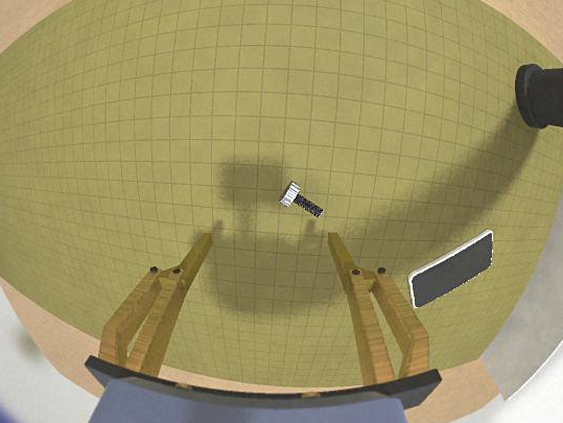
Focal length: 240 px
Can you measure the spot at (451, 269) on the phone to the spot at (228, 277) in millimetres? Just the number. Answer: 287
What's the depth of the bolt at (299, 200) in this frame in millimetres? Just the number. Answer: 215
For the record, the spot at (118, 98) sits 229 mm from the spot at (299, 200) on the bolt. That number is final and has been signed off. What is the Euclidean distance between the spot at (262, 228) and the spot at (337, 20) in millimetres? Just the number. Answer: 224
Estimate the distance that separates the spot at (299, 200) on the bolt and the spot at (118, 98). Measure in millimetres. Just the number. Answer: 229
